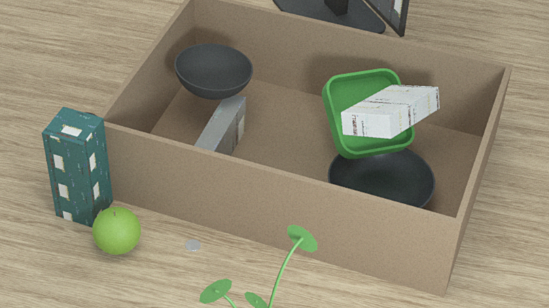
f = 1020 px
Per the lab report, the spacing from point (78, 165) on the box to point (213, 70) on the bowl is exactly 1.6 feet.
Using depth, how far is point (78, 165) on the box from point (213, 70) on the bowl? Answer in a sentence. In the real scene, point (78, 165) on the box and point (213, 70) on the bowl are separated by 1.6 feet, point to point.
